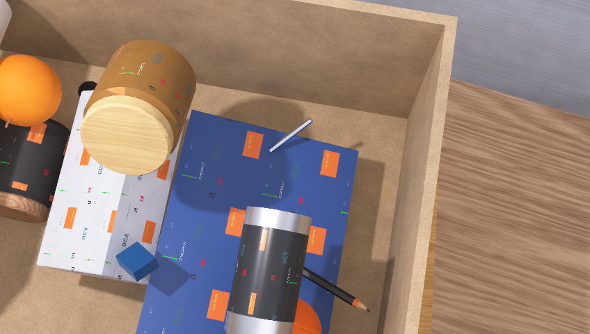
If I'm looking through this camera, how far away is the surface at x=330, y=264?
27.8 inches
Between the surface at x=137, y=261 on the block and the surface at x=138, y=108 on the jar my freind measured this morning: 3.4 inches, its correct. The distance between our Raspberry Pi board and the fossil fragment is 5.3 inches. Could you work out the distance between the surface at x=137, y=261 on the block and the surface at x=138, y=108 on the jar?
3.4 inches
